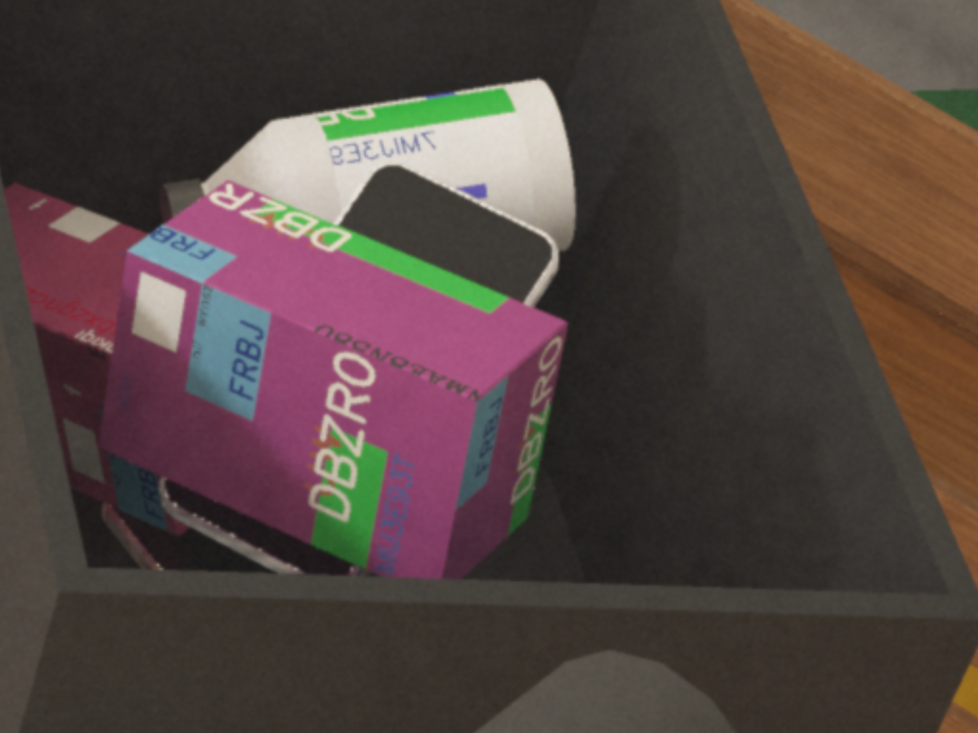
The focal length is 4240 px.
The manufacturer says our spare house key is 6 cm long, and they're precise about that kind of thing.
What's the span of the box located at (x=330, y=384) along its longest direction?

Somewhere around 15 cm.

